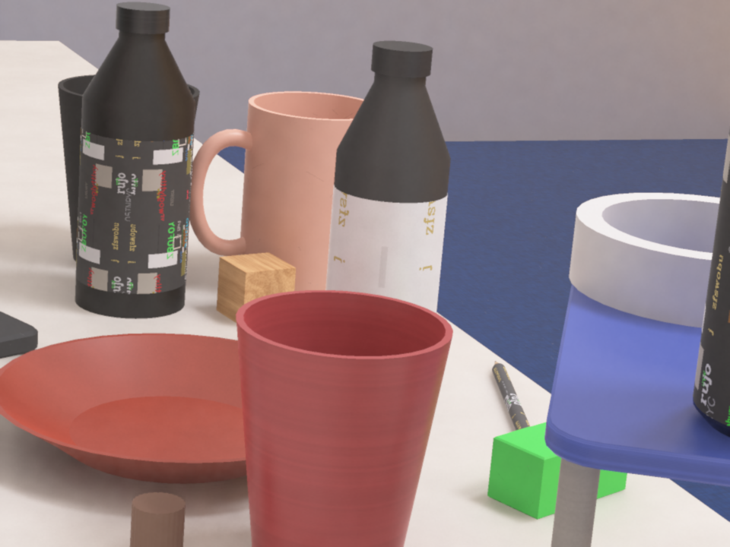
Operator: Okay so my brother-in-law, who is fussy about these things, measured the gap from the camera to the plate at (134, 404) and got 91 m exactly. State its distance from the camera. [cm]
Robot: Roughly 90.7 cm. The 91 m figure must have the wrong number or unit.
